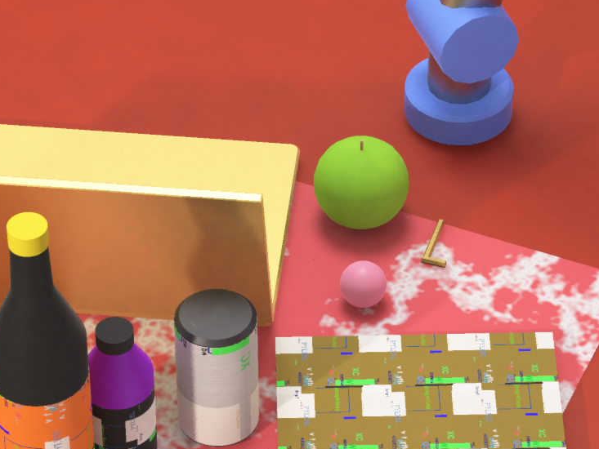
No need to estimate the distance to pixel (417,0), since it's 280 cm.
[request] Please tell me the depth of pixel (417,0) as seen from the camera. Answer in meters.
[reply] 2.8 m
